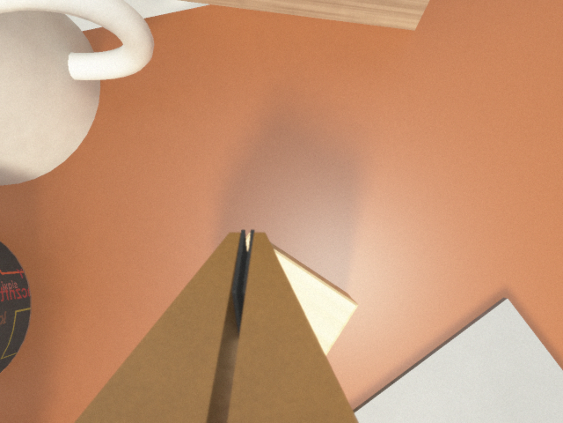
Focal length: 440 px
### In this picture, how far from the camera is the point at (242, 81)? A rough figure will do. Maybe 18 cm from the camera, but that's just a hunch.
19 cm.

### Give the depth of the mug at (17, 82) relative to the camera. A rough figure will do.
Depth: 14 cm.

